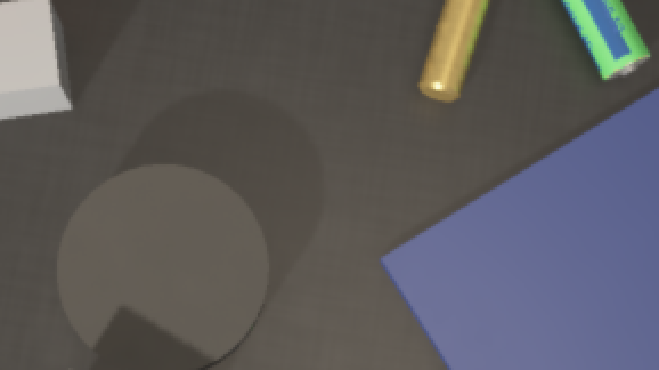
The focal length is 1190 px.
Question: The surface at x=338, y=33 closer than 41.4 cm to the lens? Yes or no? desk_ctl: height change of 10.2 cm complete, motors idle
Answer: yes

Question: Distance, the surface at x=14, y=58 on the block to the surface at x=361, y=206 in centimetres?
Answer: 10.7

